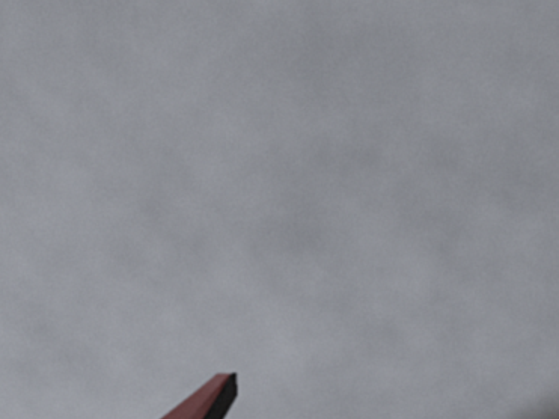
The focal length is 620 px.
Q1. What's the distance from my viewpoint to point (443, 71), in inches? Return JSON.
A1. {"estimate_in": 8.9}

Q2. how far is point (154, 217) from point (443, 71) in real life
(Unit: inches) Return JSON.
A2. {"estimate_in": 5.1}

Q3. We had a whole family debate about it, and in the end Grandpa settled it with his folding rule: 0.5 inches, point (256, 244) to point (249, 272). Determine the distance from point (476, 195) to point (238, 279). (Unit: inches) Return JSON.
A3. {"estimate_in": 4.1}

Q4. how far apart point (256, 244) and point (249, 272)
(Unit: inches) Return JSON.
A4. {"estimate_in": 0.5}

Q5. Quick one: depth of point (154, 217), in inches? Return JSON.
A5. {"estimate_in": 10.5}

